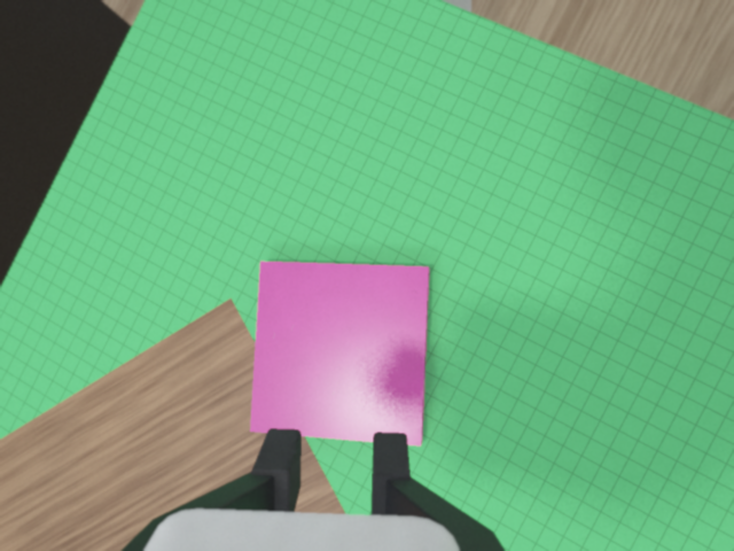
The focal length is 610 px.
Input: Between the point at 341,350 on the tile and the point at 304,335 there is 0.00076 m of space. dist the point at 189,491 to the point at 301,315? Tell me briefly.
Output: roughly 0.104 m
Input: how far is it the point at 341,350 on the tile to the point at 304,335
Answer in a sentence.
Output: It looks closer to 0.019 m, so I'd double-check that 0.00076 m.
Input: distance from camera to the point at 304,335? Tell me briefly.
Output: Looks like 0.282 m.
